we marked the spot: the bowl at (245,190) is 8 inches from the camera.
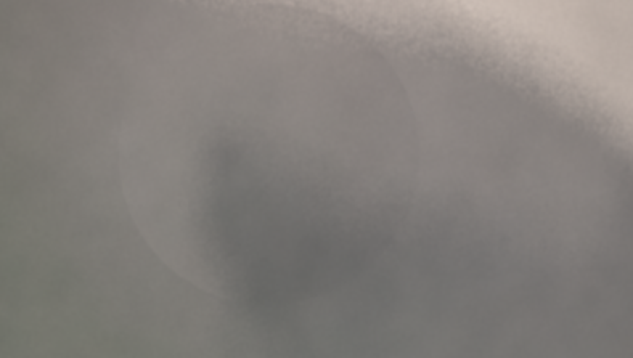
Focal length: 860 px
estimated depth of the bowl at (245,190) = 8 inches
